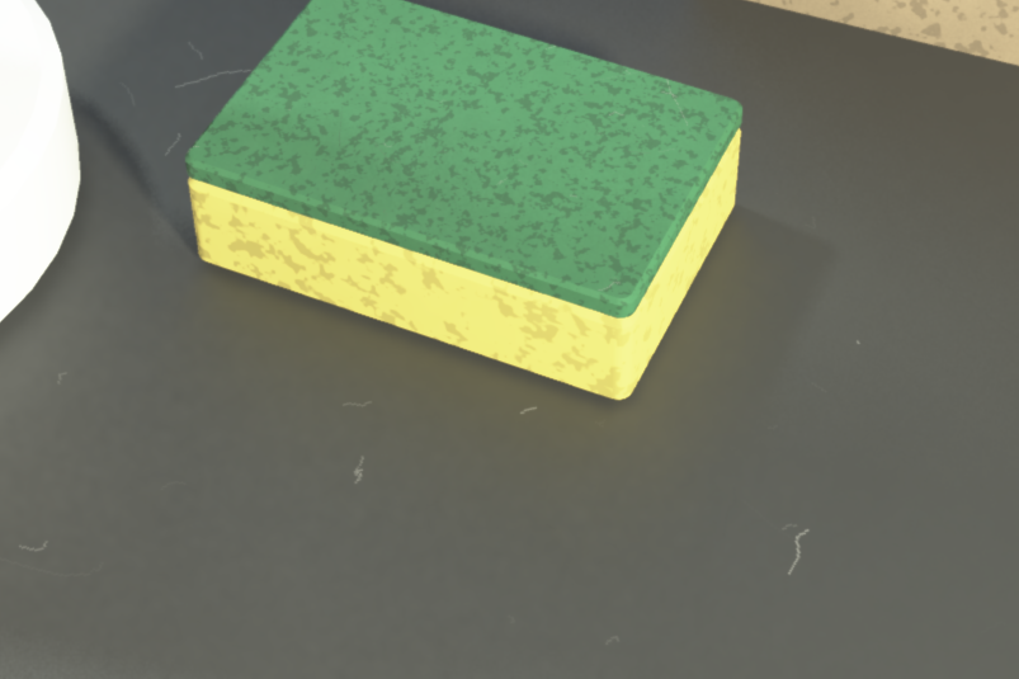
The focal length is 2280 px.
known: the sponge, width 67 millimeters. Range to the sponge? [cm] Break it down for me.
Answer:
Real span ≈ 6.7 cm (your figure)
Edge pixels: (409, 329), (509, 32)
Span in pixels = sqrt((509 - 409)^2 + (329 - 32)^2) = 313 px
Distance = focal length * real span / span in pixels = 2280 * 6.7 / 313 = 48.8 cm
